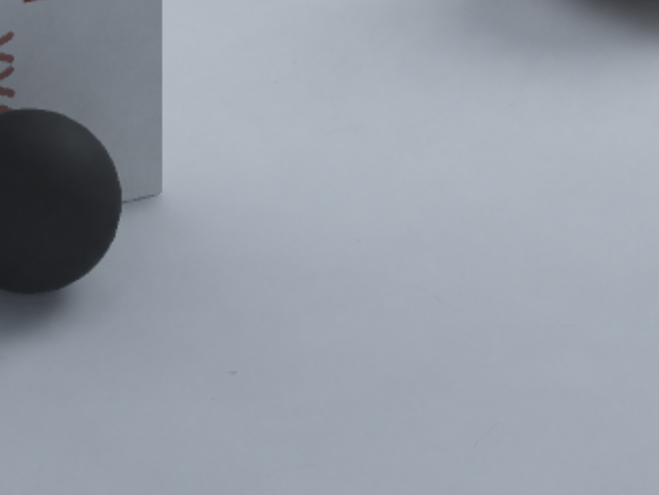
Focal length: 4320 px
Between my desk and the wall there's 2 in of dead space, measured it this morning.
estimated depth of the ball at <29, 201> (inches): 36
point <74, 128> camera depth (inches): 36
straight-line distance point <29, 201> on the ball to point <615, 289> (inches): 5
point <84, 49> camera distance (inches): 38
